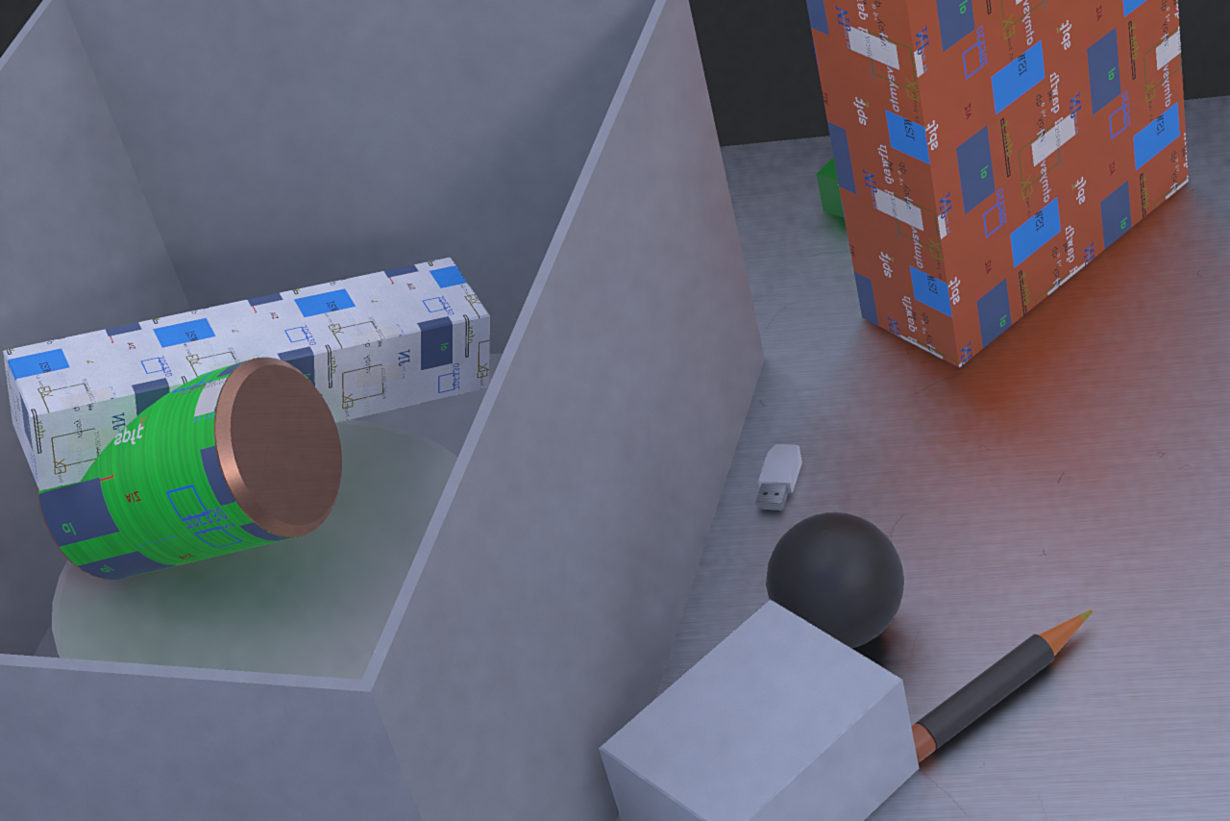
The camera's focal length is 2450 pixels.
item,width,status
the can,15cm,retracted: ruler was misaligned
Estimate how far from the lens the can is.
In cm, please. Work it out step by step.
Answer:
Physical size ≈ 6.9 cm
Endpoints: (169, 392), (210, 557)
Size in pixels = sqrt((210 - 169)^2 + (557 - 392)^2) = 170 px
Depth = focal length * physical size / size in pixels = 2450 * 6.9 / 170 = 99.4 cm
